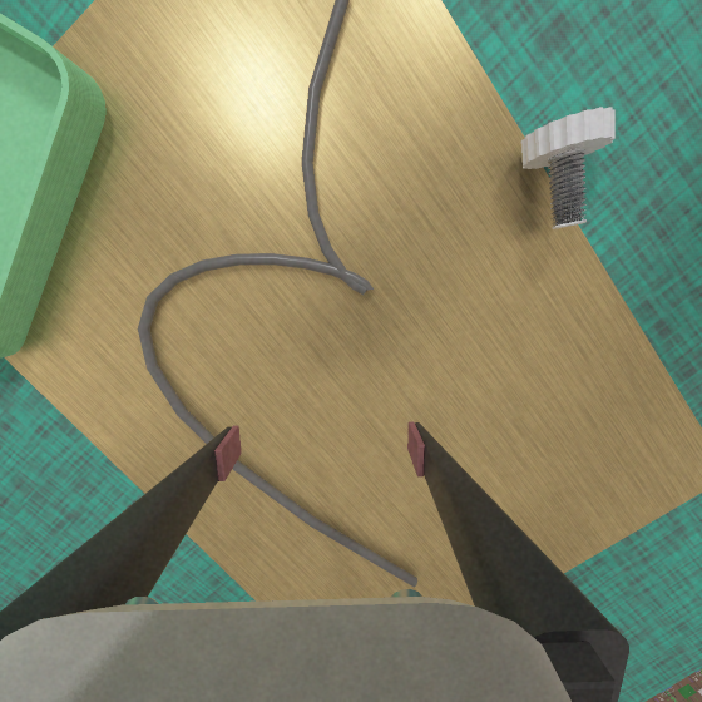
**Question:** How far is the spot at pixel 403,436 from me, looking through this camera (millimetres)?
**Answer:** Roughly 218 millimetres.

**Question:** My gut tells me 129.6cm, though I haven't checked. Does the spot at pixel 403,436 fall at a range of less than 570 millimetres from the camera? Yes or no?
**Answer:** Yes.

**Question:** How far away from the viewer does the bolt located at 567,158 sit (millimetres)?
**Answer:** Roughly 160 millimetres.

